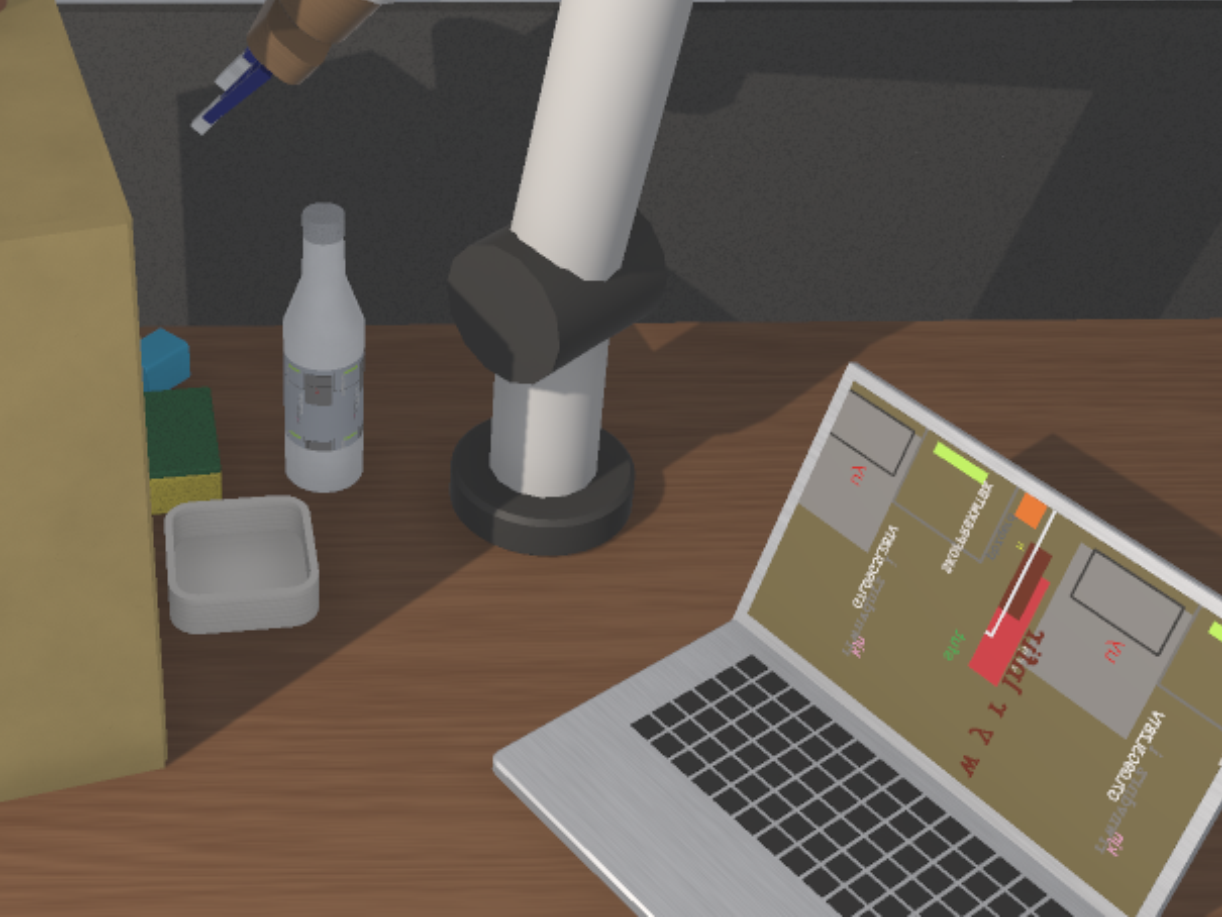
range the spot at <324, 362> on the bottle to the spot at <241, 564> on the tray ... 0.5 feet
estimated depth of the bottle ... 4.6 feet
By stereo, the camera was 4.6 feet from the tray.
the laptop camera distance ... 4.1 feet
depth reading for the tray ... 4.6 feet
